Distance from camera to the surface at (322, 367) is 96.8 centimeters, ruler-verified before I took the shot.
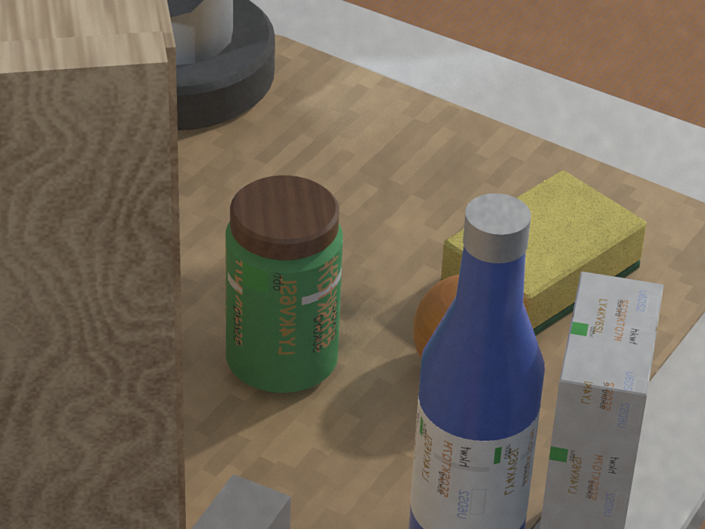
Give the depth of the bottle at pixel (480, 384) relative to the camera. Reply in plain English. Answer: The depth is 81 centimeters.
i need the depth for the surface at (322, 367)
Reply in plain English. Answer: Depth: 96.8 centimeters.
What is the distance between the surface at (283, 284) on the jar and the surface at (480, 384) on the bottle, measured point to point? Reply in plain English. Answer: It comes to 14.5 centimeters.
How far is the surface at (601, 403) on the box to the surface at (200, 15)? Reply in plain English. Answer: I get 39.7 centimeters.
